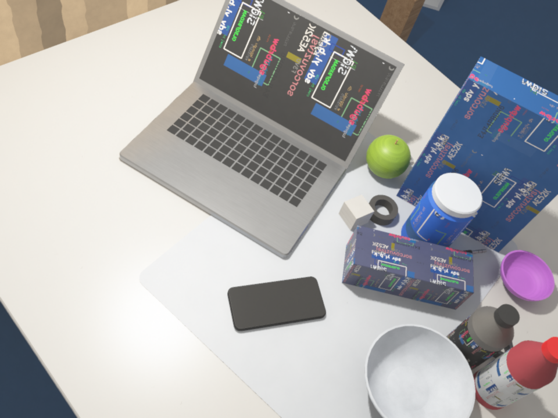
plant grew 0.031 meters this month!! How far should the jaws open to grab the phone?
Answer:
0.067 meters.
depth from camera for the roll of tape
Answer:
1.007 meters.
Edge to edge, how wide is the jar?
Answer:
0.078 meters.
